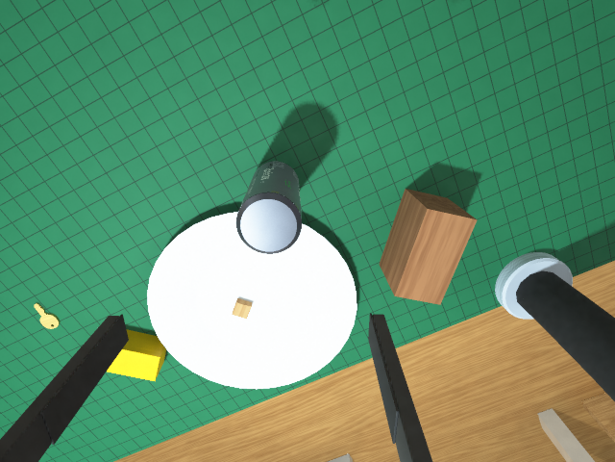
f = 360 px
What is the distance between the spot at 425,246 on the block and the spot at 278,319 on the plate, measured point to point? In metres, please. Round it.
Around 0.22 meters.
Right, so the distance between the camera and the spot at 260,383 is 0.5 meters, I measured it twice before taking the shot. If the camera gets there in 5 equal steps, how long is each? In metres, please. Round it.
It works out to 0.1 meters.
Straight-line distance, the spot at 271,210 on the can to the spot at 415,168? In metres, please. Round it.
I get 0.21 meters.
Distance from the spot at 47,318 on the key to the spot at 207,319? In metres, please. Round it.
0.2 meters
